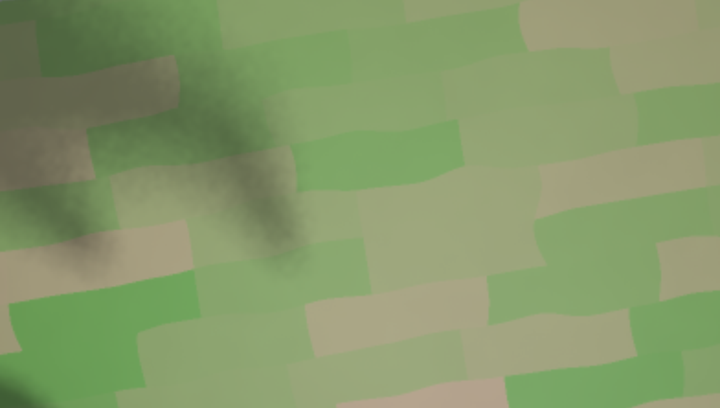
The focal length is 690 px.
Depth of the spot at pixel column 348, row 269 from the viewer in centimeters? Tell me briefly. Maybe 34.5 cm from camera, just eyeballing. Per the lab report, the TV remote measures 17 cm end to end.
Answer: 29.8 cm or so.
